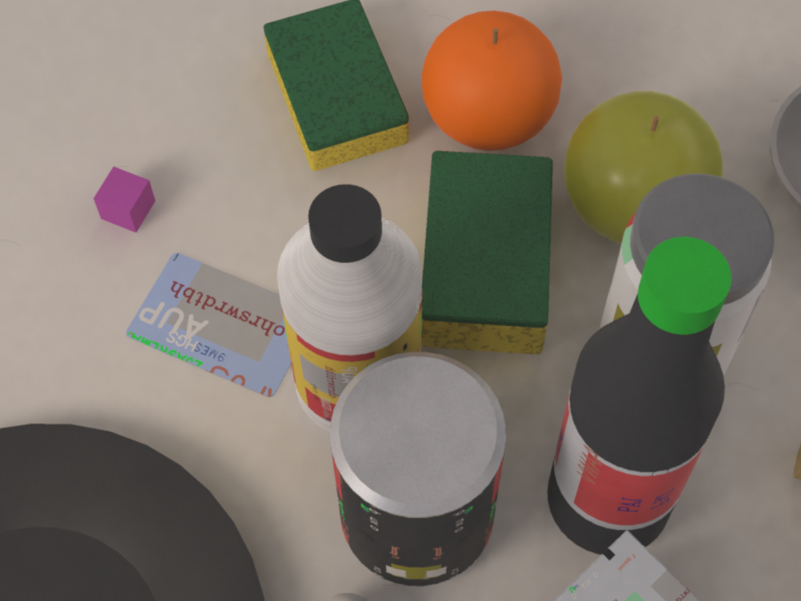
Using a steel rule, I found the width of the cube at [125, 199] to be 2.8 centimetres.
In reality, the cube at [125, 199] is 2.8 centimetres wide.
